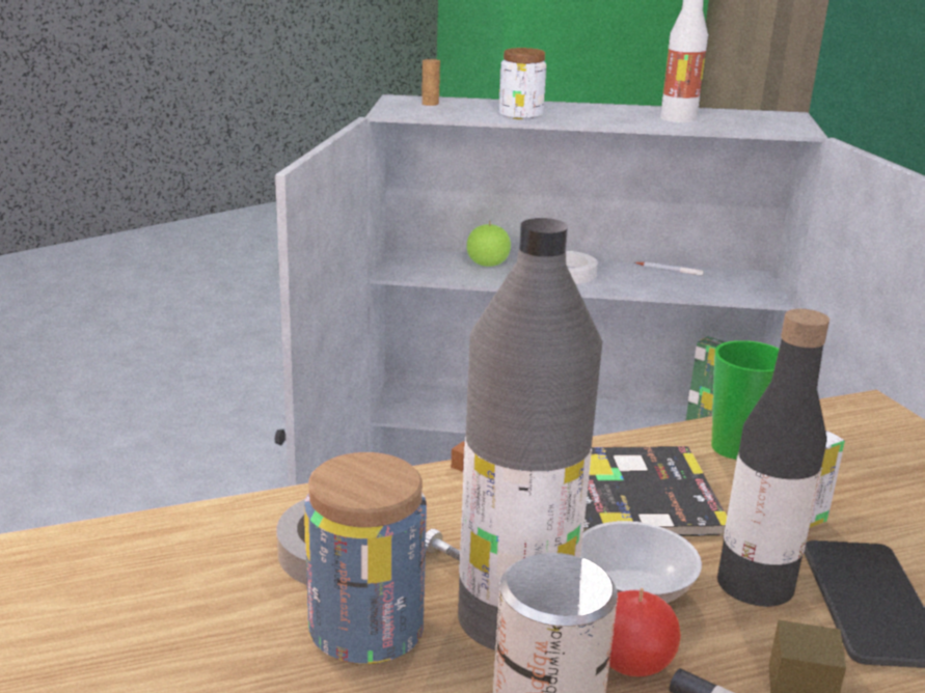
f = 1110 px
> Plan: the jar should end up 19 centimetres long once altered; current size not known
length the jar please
Approximately 14.9 centimetres.
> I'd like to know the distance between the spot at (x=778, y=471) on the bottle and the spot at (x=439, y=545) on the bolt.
Approximately 27.1 centimetres.
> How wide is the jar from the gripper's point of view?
Approximately 8.2 centimetres.
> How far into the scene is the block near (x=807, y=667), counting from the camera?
Approximately 74.4 centimetres.
